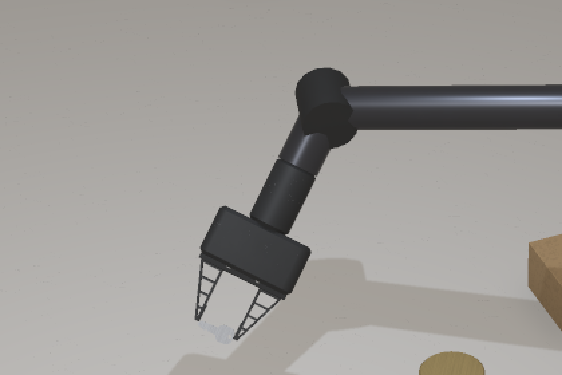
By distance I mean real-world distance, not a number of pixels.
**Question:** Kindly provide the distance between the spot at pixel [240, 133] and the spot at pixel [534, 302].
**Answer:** ~0.48 m

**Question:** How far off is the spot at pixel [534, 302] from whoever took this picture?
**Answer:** ~4.19 m

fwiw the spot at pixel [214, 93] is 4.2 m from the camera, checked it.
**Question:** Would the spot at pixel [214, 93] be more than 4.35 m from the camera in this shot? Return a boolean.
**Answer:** false

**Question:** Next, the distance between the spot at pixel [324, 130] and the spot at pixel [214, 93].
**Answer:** ~0.57 m

